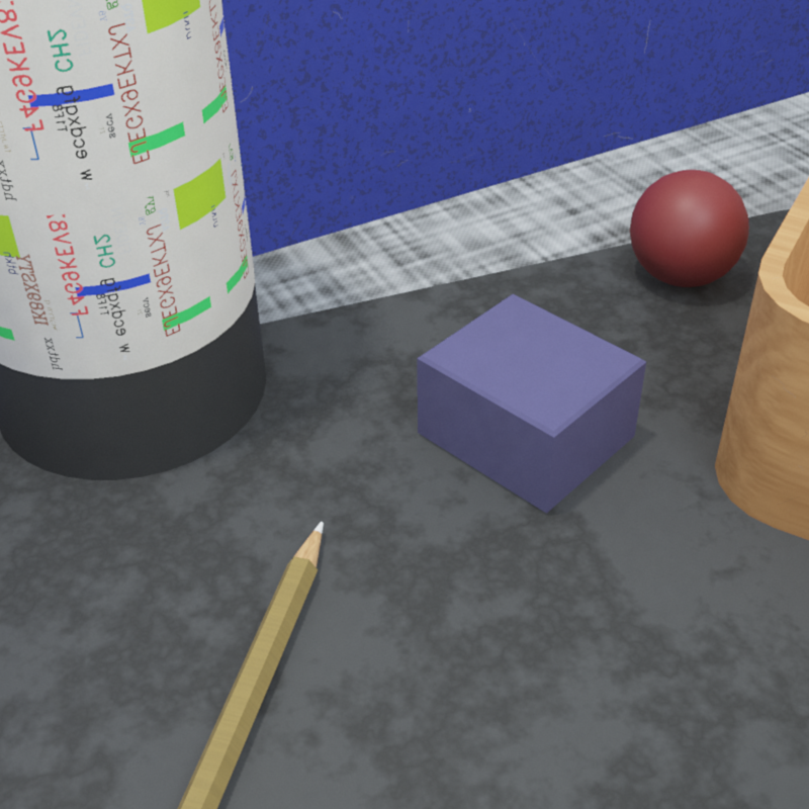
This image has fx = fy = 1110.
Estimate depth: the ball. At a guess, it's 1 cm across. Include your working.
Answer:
True span ≈ 4.1 cm
Opposite edges: (630, 228), (748, 228)
Apparent span = 748 - 630 = 118 px
Distance = focal length · true span / apparent span = 1110 · 4.1 / 118 = 38.6 cm
